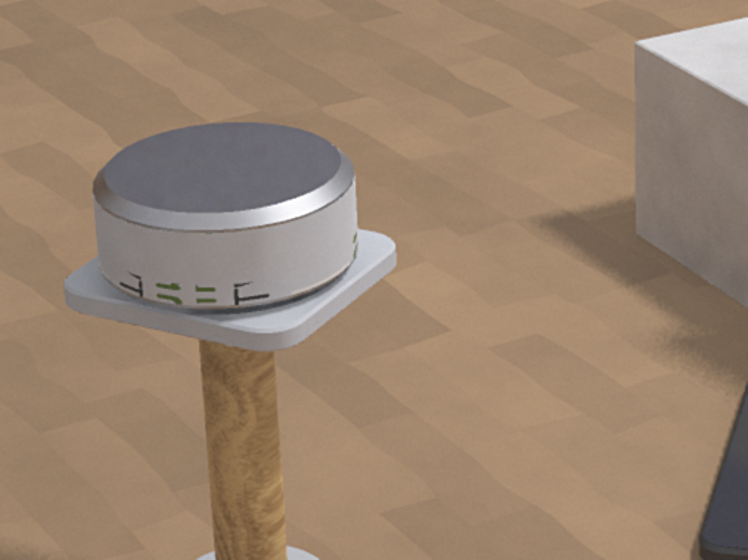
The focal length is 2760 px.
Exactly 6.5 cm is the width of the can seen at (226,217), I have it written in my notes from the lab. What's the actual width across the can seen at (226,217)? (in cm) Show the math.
Actual span ≈ 6.5 cm (as stated)
So the width is 6.5 cm.
